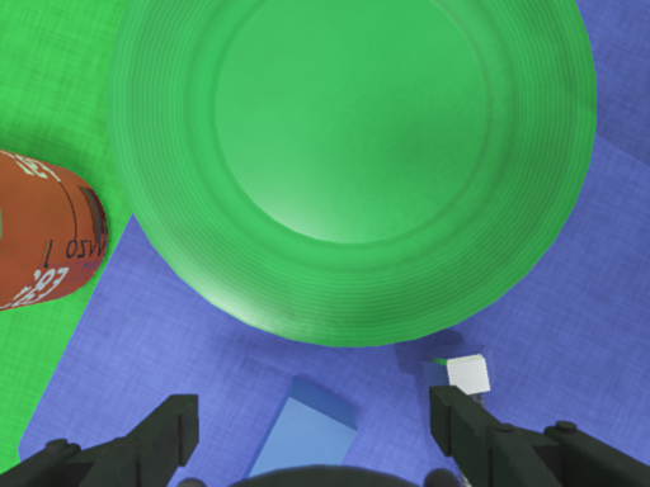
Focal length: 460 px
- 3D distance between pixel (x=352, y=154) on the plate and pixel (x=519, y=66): 0.097 m
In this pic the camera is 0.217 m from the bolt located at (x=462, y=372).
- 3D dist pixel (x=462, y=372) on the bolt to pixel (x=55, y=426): 0.216 m
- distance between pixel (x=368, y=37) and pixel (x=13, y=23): 0.193 m
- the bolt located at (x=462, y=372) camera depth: 0.217 m
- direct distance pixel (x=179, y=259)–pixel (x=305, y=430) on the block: 0.103 m
